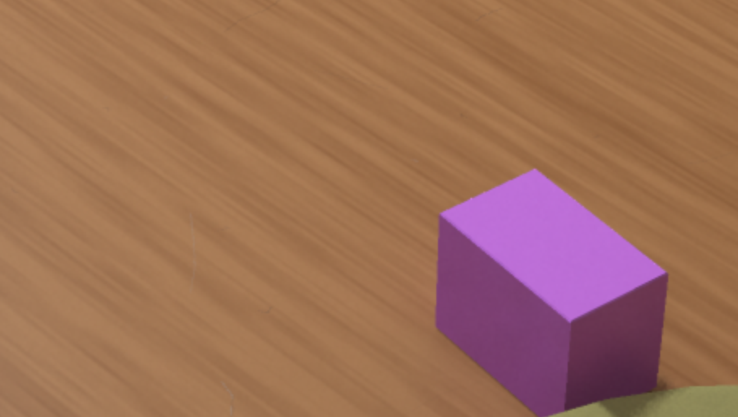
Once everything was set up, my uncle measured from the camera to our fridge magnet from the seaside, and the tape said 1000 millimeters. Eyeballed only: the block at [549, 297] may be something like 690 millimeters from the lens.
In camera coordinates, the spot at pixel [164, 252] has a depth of 679 millimeters.
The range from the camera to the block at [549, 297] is 613 millimeters.
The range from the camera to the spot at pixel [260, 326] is 658 millimeters.
